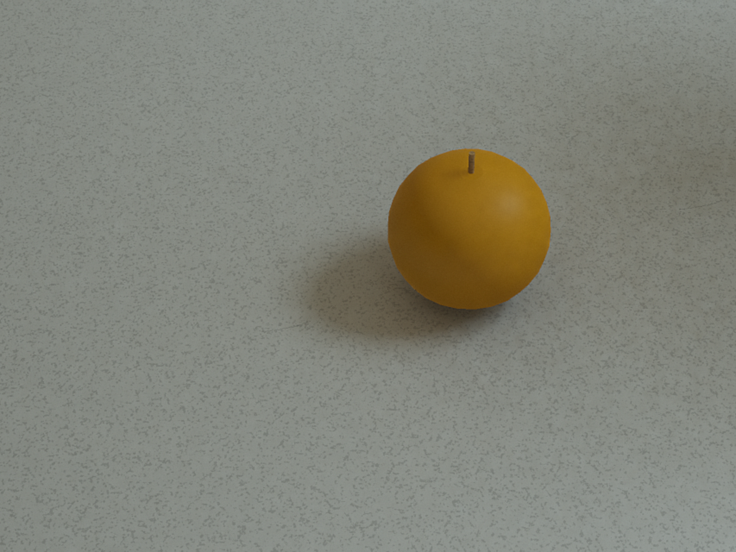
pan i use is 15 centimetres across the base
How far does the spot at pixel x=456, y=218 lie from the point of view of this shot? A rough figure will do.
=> I'd estimate 61 centimetres.
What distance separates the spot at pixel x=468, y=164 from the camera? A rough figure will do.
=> Its depth is about 62 centimetres.
